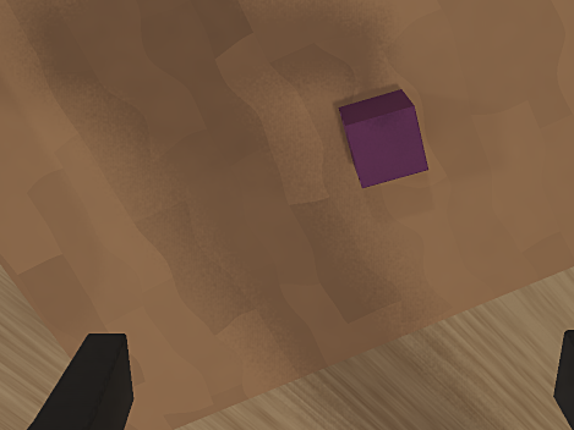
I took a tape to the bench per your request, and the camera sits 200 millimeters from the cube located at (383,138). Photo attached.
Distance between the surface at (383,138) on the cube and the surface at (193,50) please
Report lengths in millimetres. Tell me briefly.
I get 63 millimeters.
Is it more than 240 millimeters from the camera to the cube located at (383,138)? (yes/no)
no
